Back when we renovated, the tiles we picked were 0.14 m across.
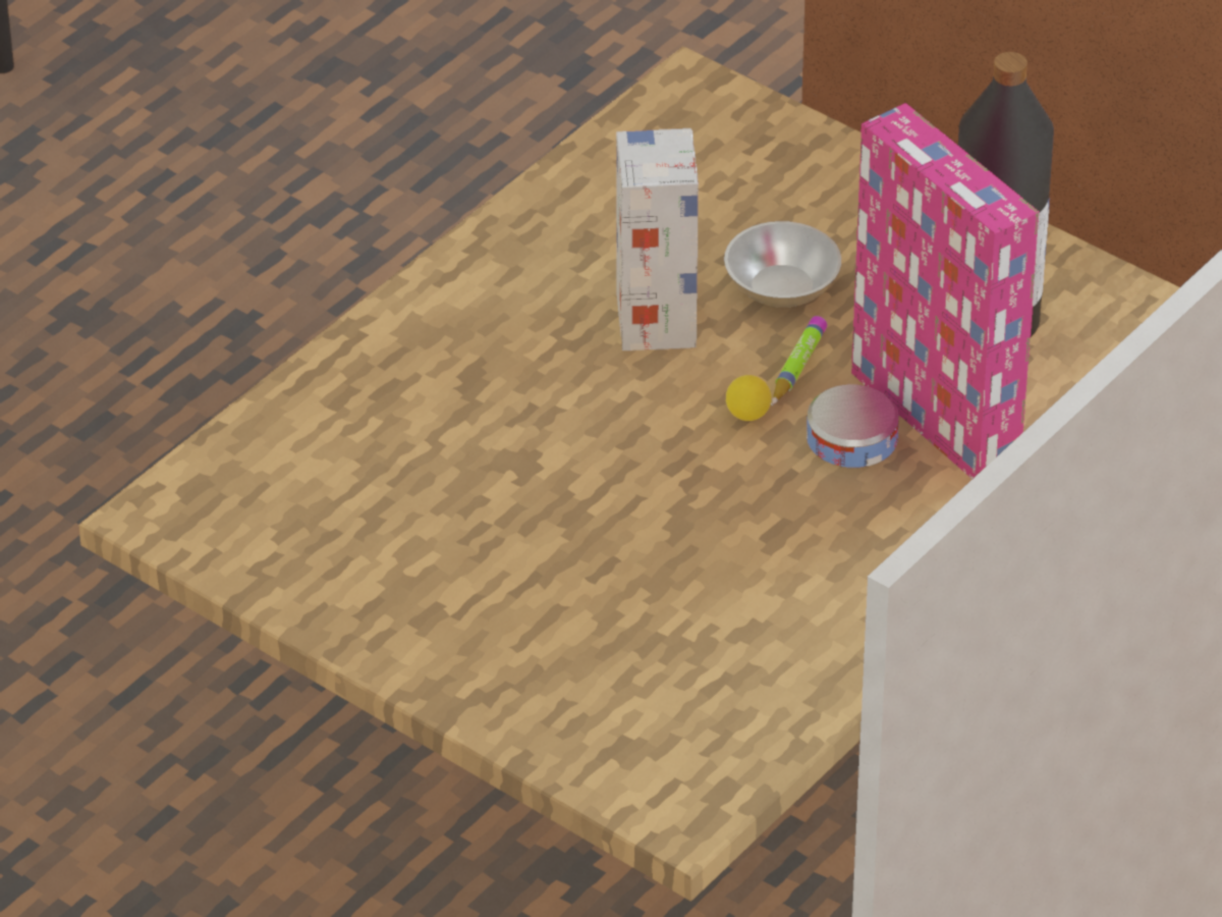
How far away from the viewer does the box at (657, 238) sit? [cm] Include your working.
True size: about 21.7 cm
Edges: (657, 130), (657, 348)
Size in pixels = 348 - 130 = 218 px
Focal length: about 5060 px
Distance from the camera = focal length * true size / size in pixels = 5060 * 21.7 / 218 = 503.7 cm
